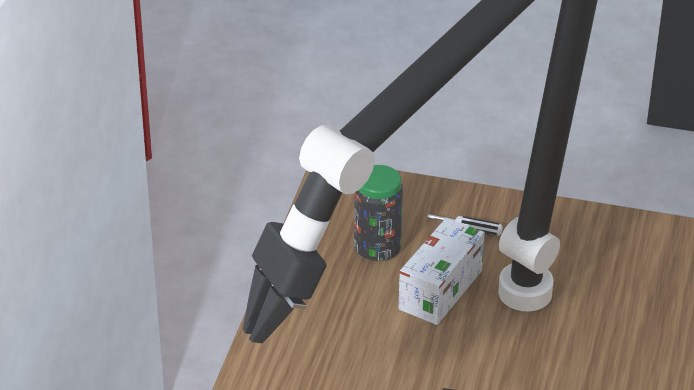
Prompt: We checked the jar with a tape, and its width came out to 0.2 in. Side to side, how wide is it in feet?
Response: About 0.2 feet, going by the photo. Is 0.2 in a typo?

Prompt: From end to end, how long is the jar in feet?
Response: 0.5 feet

